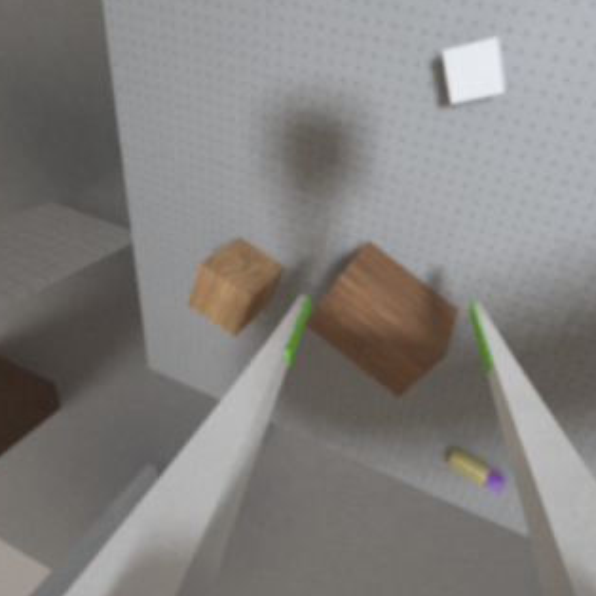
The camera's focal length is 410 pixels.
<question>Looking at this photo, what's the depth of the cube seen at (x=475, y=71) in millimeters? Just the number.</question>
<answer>155</answer>
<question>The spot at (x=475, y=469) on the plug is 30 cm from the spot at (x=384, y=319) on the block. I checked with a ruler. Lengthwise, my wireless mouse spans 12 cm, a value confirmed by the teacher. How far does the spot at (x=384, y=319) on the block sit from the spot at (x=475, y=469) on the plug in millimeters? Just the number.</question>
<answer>300</answer>
